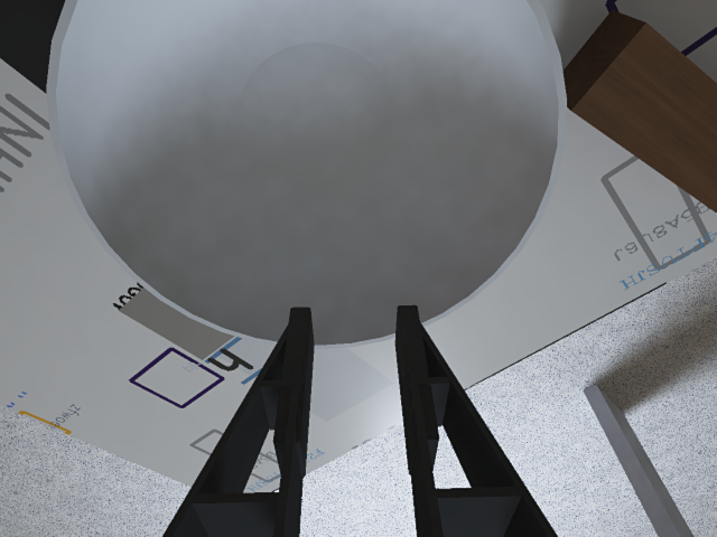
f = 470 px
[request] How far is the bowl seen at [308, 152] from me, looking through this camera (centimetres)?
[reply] About 23.4 cm.
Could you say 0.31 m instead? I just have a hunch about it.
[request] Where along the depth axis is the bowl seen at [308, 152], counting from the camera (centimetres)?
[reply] About 23.4 cm.
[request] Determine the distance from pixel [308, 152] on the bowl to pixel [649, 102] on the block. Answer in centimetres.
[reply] About 15.3 cm.
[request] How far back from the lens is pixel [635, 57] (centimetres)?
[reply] About 18.9 cm.
